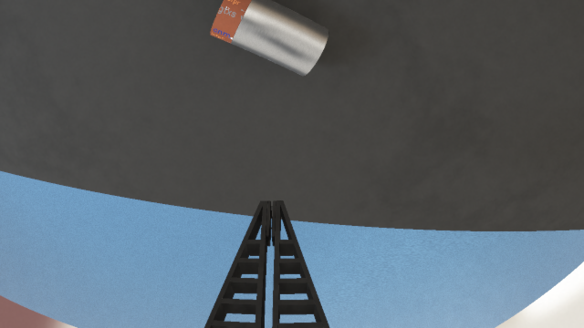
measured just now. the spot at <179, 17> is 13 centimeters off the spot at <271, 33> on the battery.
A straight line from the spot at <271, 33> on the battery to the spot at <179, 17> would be 13 centimeters long.
